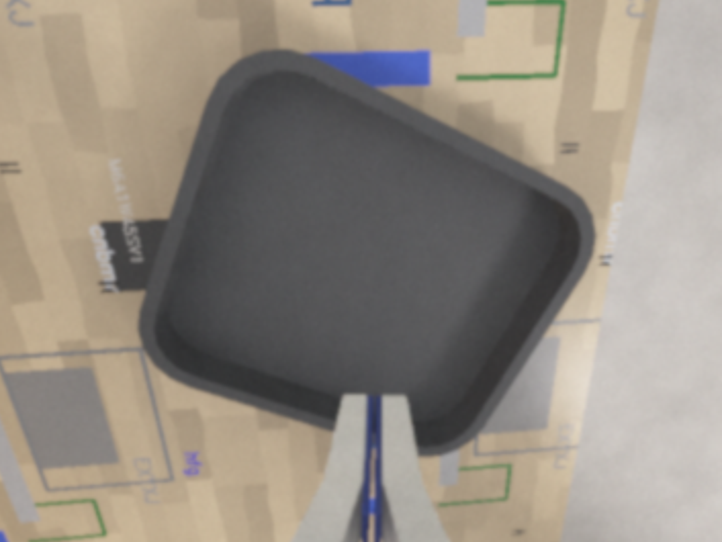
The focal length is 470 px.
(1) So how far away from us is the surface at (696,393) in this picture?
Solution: About 23.7 cm
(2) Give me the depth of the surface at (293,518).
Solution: About 24.9 cm
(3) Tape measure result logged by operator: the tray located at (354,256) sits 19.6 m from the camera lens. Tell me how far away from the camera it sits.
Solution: I think there's been a mix-up: it looks like 19.6 cm, not 19.6 m.
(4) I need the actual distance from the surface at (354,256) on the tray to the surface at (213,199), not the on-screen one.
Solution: About 6 cm
